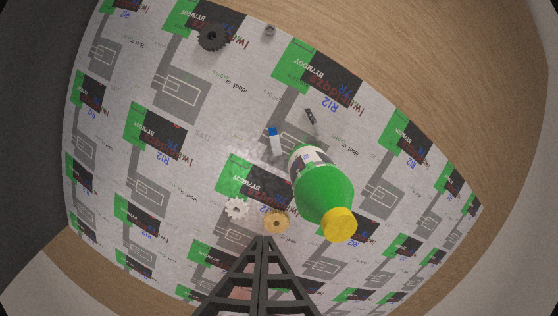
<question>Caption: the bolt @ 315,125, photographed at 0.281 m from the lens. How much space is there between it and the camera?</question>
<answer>0.281 m</answer>
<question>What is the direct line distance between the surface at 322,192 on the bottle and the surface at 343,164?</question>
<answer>Approx. 0.158 m</answer>
